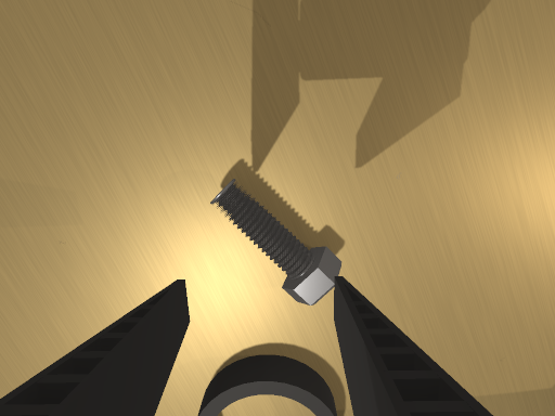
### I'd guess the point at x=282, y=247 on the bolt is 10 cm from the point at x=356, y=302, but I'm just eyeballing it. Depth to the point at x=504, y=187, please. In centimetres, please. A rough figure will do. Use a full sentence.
Seen from the camera, the point at x=504, y=187 lies at a depth of 19 cm.

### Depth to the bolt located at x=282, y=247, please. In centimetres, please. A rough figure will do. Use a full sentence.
The range from the camera to the bolt located at x=282, y=247 is 17 cm.

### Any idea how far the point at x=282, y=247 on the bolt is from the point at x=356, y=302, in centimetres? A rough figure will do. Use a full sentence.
The 3D distance between the point at x=282, y=247 on the bolt and the point at x=356, y=302 comes to 9 cm.

